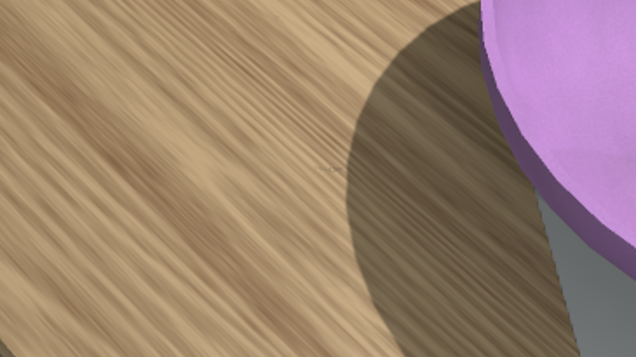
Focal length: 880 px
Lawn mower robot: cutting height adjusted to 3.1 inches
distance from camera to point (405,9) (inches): 10.6
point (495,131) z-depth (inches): 9.7
